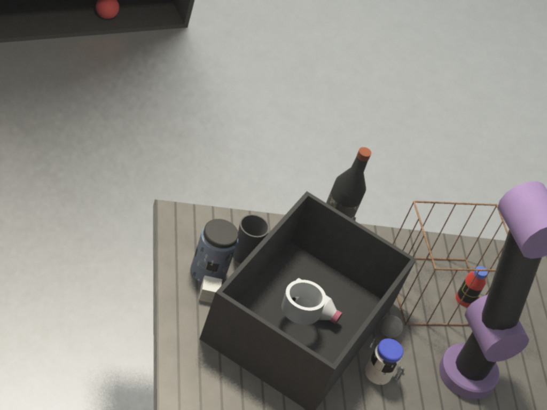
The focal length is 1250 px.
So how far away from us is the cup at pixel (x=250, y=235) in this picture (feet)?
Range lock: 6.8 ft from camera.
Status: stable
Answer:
6.8
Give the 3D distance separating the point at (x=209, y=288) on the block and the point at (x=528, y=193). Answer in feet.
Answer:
1.8
